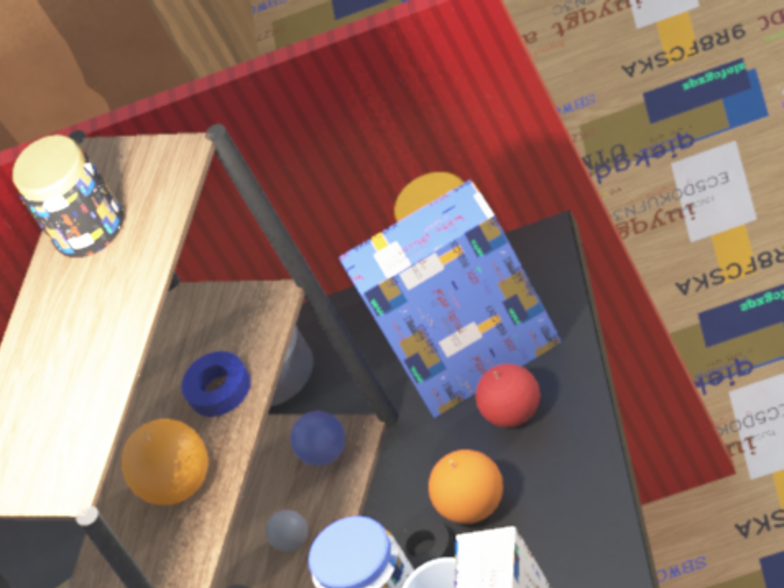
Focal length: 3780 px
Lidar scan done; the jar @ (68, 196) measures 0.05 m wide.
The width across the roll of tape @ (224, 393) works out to 0.05 m.
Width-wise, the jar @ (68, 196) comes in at 0.05 m.
